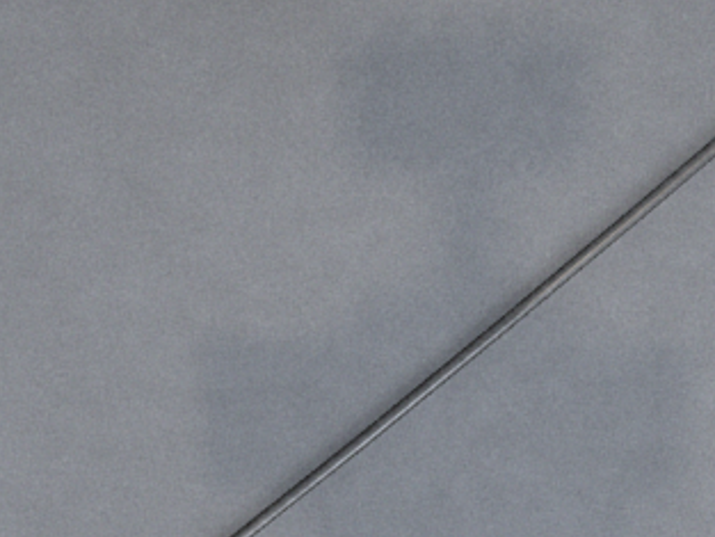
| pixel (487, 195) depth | 23.1 cm |
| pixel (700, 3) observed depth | 21.5 cm |
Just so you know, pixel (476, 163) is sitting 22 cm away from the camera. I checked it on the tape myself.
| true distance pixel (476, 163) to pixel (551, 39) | 3.9 cm |
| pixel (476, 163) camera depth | 22 cm |
